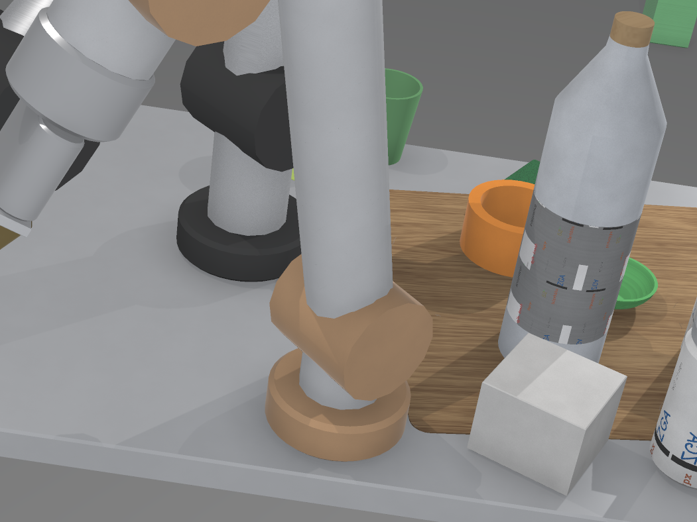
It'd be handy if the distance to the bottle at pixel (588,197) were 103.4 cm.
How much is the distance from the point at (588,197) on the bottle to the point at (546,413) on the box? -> 17.3 cm
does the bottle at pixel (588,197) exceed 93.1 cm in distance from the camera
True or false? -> true
